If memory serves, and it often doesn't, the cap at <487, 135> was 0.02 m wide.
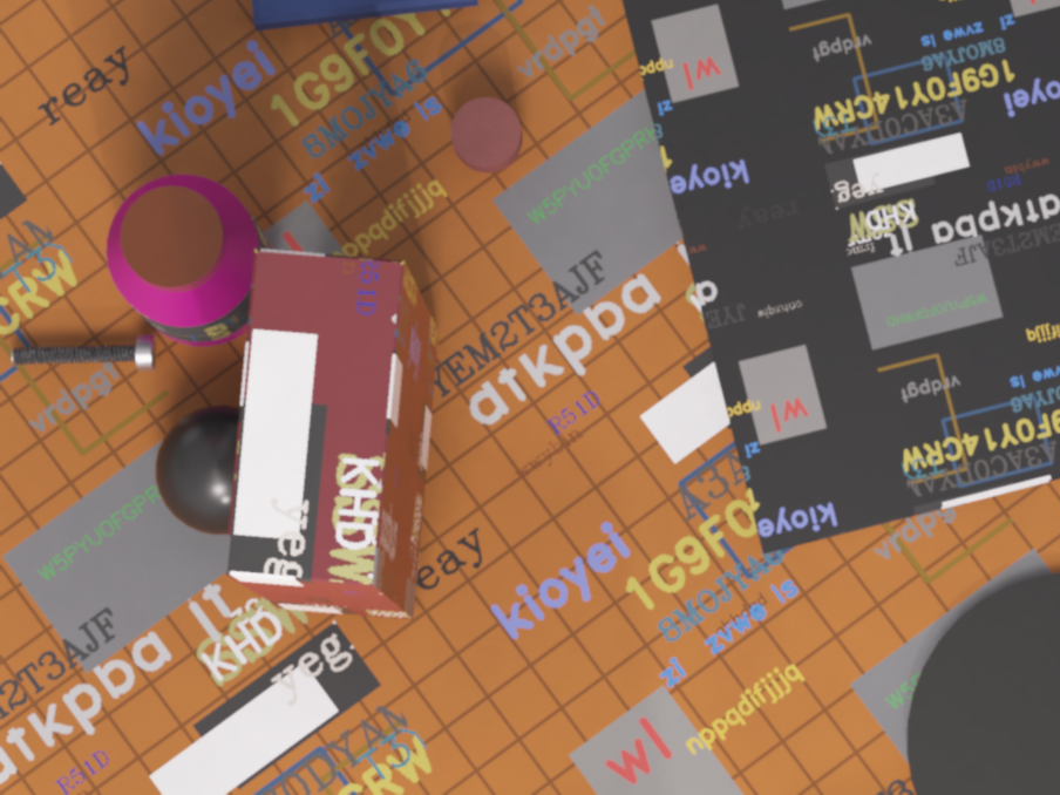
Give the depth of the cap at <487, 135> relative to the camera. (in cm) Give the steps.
Physical span ~ 2.1 cm
Opposite edges: (452, 143), (520, 126)
Span in the image = sqrt((520 - 452)**2 + (143 - 126)**2) = 70 px
Focal length ~ 5160 px
Distance = focal length * physical span / span in the image = 5160 * 2.1 / 70 = 154.8 cm
